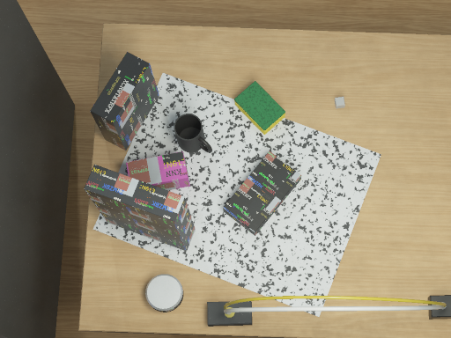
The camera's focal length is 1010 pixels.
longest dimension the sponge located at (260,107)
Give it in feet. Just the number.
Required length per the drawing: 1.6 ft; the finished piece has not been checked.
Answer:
0.4
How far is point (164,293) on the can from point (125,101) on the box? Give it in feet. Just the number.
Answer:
1.5
